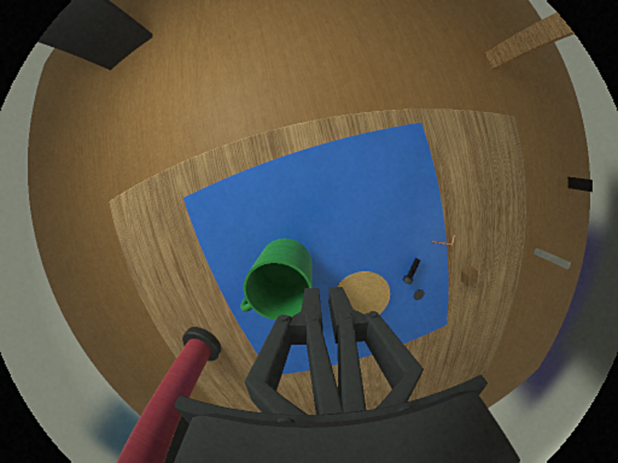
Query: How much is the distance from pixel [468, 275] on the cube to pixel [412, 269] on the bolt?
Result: 13.4 cm
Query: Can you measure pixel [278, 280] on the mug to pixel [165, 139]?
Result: 120.2 cm
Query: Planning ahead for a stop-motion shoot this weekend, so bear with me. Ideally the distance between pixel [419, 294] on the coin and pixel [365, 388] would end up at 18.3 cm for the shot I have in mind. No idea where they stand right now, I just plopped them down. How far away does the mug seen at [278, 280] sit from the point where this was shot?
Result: 32.7 cm
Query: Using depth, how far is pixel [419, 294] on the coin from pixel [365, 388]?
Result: 29.9 cm
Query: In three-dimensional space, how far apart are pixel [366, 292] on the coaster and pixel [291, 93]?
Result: 102 cm
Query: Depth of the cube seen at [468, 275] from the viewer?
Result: 30.5 cm
